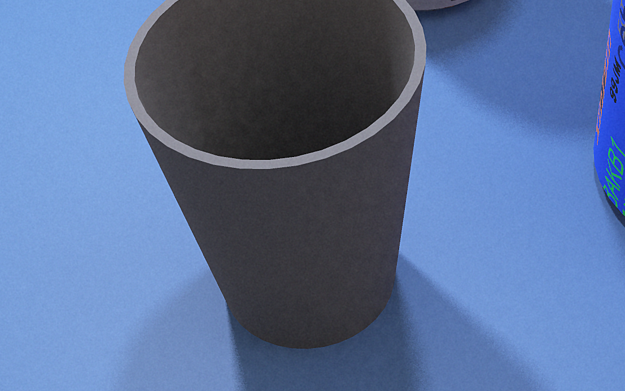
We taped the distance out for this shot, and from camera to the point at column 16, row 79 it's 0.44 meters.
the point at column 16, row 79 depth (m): 0.44
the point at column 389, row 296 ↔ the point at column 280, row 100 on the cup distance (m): 0.068
